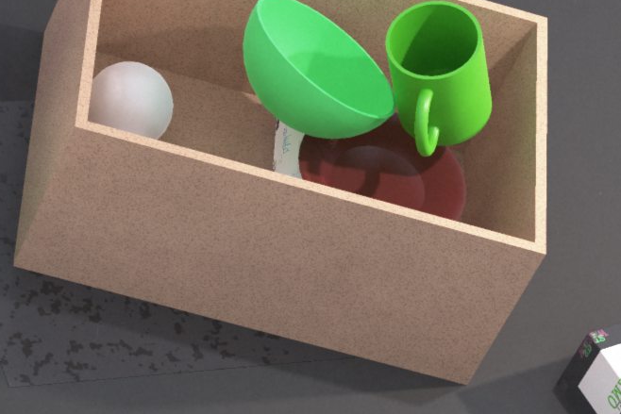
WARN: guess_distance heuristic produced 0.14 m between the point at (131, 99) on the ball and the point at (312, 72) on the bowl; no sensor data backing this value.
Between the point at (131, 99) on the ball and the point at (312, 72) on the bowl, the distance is 0.15 m.
